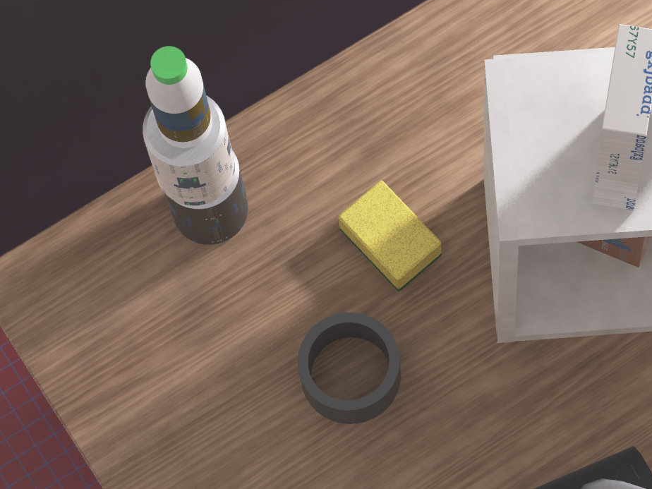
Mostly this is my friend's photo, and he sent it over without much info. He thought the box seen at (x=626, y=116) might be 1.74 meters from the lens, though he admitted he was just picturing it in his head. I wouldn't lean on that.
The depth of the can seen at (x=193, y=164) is 2.35 meters.
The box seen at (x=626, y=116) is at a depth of 2.09 meters.
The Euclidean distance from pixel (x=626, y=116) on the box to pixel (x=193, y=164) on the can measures 0.45 meters.
